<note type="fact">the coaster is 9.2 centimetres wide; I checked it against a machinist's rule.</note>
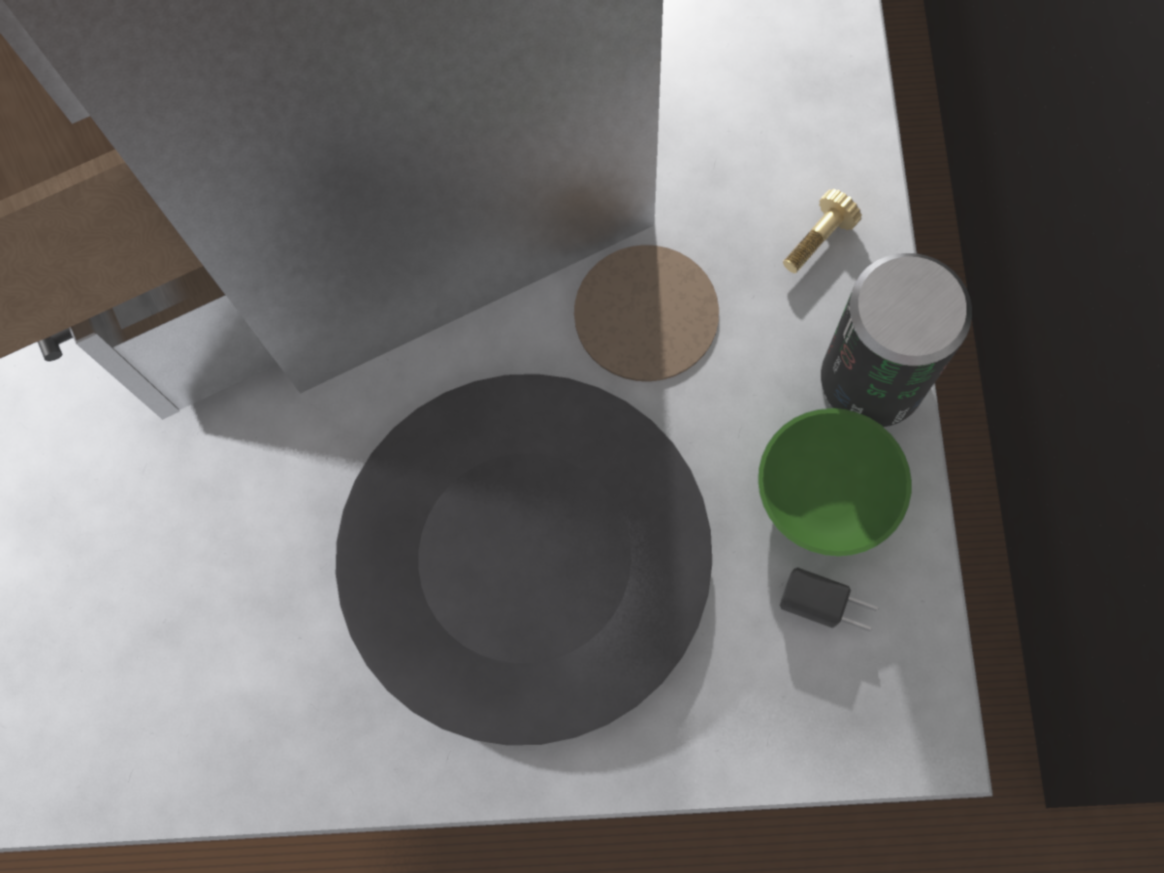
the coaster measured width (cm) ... 9.2
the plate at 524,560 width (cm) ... 22.6
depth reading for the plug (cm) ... 75.6
